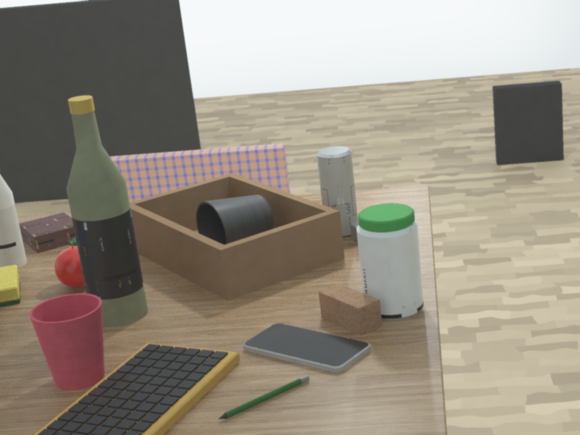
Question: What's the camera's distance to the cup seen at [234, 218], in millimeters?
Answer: About 1628 mm.

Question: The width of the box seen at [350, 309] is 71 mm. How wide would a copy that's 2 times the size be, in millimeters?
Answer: 142 mm.

